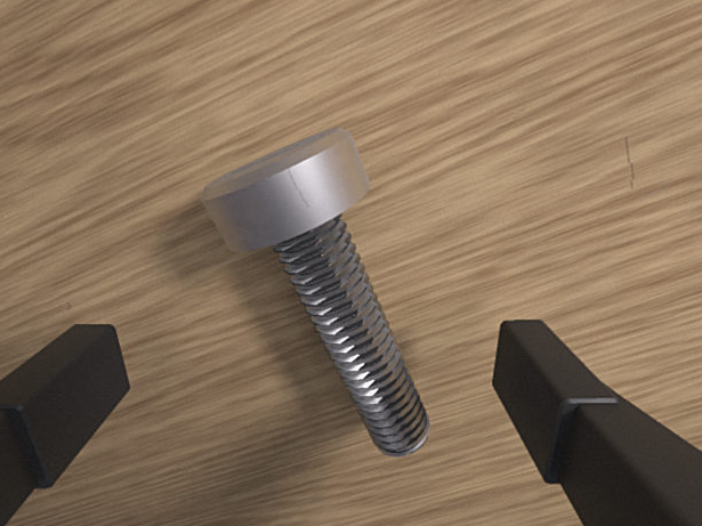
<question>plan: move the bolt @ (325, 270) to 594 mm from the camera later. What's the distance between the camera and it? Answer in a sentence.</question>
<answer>Seen from the camera, the bolt @ (325, 270) lies at a depth of 94 mm.</answer>
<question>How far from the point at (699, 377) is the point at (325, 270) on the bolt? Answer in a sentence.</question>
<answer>A string stretched from the point at (325, 270) on the bolt to the point at (699, 377) would measure 147 mm.</answer>
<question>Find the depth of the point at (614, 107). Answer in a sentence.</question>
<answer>The point at (614, 107) is at a depth of 105 mm.</answer>
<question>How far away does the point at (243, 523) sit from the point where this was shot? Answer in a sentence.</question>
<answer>The scene depth at the point at (243, 523) is 173 mm.</answer>
